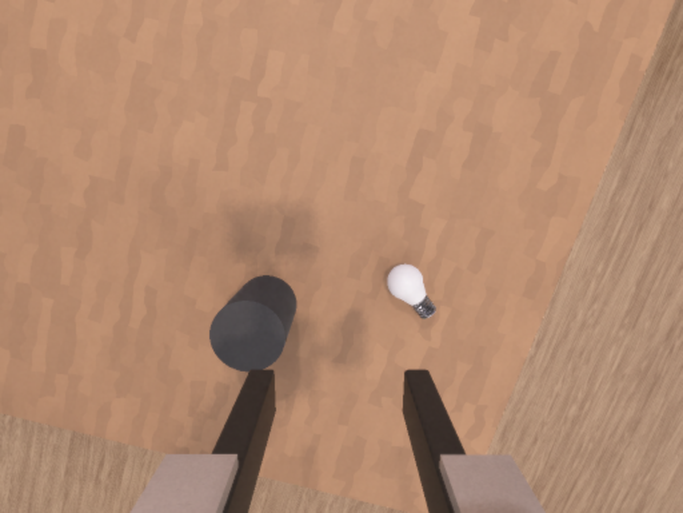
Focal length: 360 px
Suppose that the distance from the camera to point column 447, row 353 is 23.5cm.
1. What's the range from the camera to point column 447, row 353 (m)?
0.235 meters
